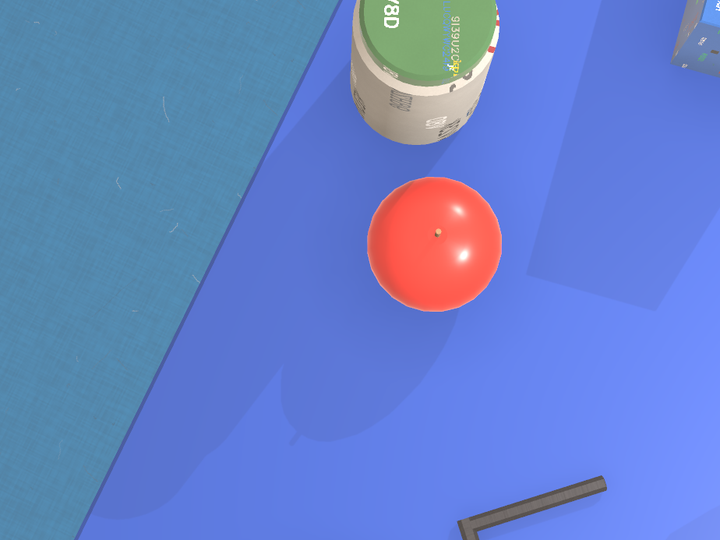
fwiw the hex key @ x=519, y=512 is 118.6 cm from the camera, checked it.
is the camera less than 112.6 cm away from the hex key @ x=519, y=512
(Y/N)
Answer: N
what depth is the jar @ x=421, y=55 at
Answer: 106.5 cm
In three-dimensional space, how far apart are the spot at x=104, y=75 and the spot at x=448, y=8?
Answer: 116.1 cm
